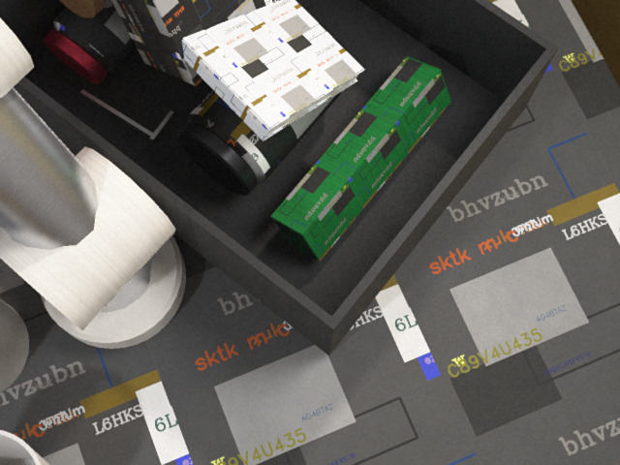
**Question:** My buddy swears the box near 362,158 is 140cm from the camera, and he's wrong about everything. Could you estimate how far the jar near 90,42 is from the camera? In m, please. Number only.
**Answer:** 0.808

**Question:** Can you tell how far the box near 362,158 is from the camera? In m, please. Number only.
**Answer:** 0.786

